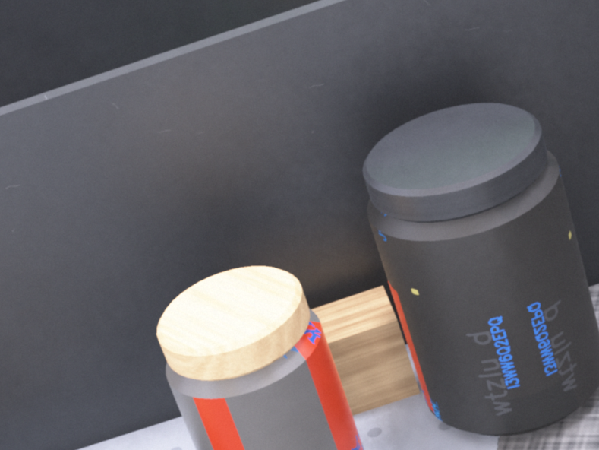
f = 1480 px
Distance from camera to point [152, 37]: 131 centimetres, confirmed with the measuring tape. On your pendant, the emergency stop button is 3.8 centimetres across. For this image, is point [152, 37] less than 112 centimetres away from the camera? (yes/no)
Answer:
No
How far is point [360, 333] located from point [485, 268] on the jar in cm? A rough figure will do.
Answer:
Around 11 centimetres
